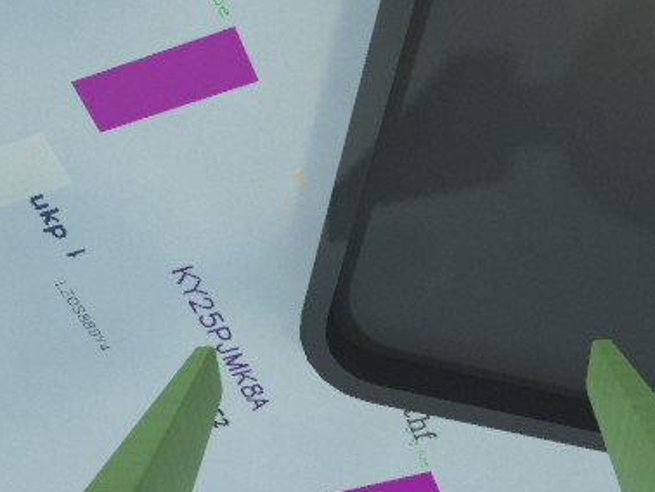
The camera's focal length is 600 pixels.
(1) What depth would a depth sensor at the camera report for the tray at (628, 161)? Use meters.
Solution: 0.15m
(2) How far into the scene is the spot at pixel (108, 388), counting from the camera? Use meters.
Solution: 0.21m
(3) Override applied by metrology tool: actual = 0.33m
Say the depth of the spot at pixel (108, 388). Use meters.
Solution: 0.33m
